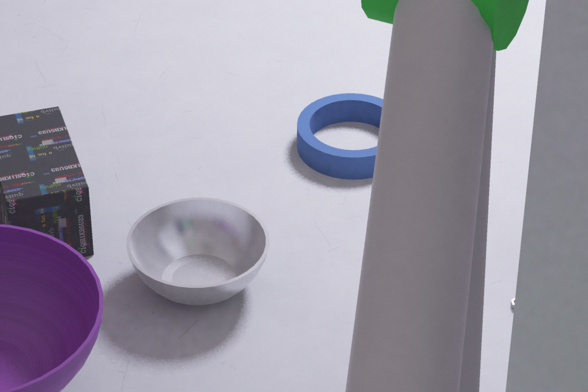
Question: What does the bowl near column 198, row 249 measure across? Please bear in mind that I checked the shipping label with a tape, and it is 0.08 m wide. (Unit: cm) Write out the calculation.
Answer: Depth ~ 148.9 cm
Edges: (127, 251), (267, 251)
Span in the image = 267 - 127 = 140 px
Focal length ~ 1880 px
Physical span = depth * span in the image / focal length = 148.9 * 140 / 1880 = 11.1 cm
